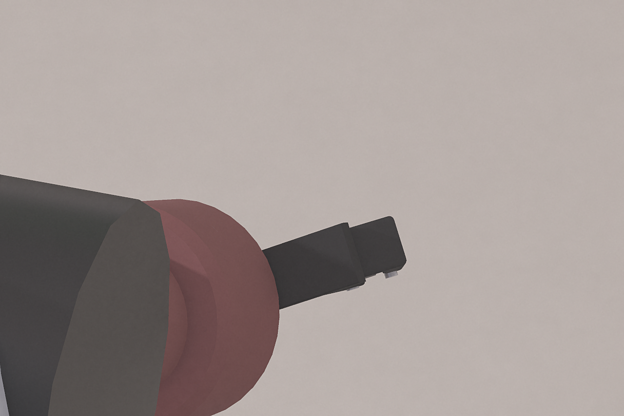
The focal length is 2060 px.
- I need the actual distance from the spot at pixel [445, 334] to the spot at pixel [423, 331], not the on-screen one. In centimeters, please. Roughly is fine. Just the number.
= 2
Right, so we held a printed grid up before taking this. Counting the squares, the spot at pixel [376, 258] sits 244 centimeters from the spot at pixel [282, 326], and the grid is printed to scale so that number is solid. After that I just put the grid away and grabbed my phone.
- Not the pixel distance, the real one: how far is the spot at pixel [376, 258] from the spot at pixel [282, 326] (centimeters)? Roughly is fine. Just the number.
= 244
